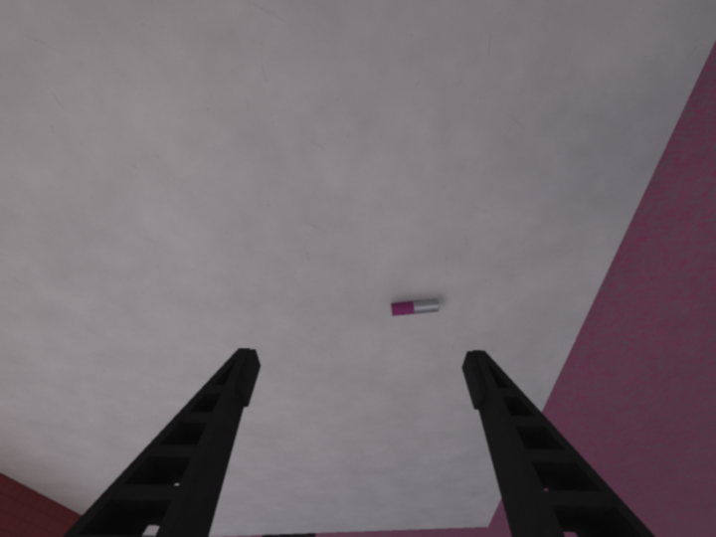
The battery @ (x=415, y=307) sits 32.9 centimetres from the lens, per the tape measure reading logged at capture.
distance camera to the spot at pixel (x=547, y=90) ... 22.1 centimetres
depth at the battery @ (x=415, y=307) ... 32.9 centimetres
